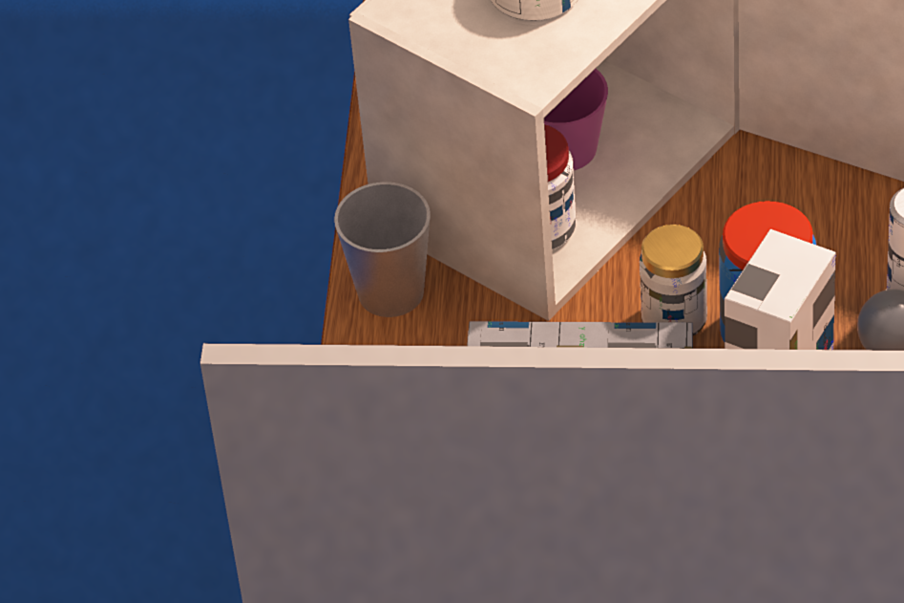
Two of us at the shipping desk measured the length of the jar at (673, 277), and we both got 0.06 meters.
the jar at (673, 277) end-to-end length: 0.06 meters
